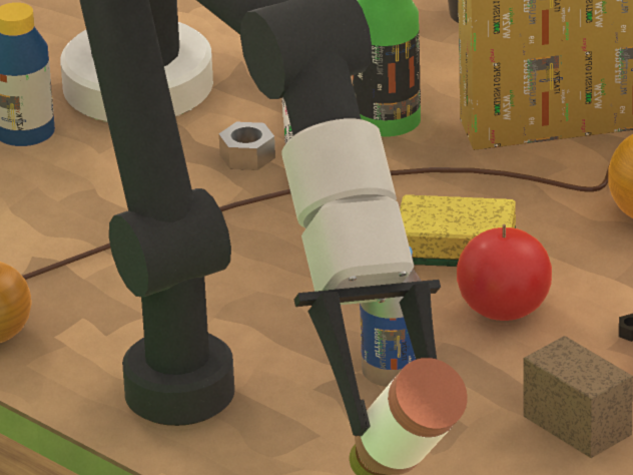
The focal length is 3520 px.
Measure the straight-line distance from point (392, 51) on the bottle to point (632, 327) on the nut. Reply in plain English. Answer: The distance is about 0.34 m.
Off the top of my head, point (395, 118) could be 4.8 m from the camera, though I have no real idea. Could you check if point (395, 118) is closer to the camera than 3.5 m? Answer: yep
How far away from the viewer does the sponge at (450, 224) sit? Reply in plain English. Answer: It's roughly 2.63 m from the lens.
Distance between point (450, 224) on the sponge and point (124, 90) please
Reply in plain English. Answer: Estimated: 0.35 m.
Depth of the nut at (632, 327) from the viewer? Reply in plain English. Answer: Approximately 2.54 m.
